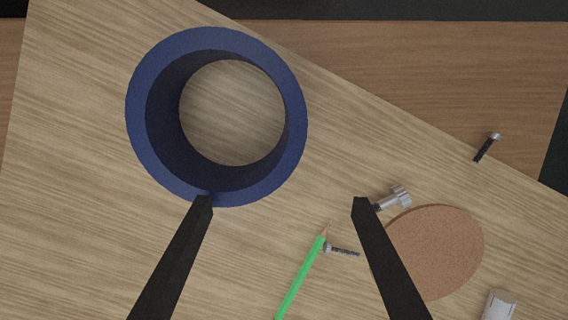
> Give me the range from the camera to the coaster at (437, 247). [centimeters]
21.1 cm
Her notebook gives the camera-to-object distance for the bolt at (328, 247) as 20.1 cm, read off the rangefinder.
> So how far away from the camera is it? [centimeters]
20.1 cm
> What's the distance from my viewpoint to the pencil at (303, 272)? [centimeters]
20.9 cm
